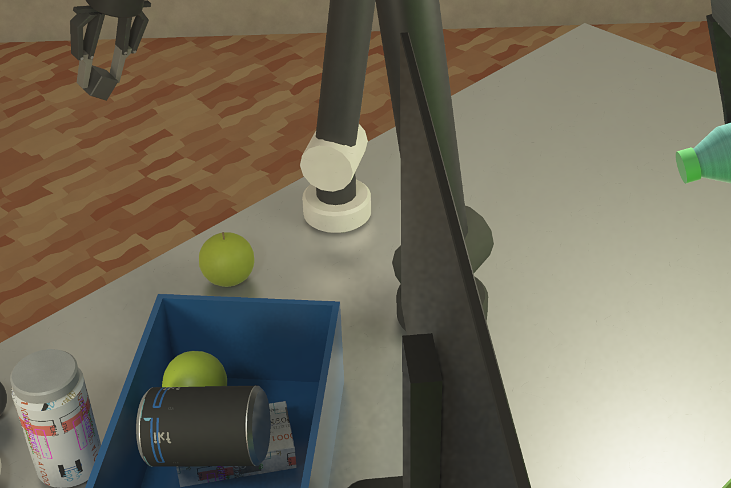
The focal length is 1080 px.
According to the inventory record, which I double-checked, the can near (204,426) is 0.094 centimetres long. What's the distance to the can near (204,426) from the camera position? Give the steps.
0.094 centimetres can't be right, so I'll go by the picture.
Actual size ≈ 12.4 cm
Edges: (136, 426), (270, 425)
Size in pixels = √((270 - 136)² + (426 - 425)²) = 134 px
Depth = focal length · actual size / size in pixels = 1080 · 12.4 / 134 = 99.9 cm
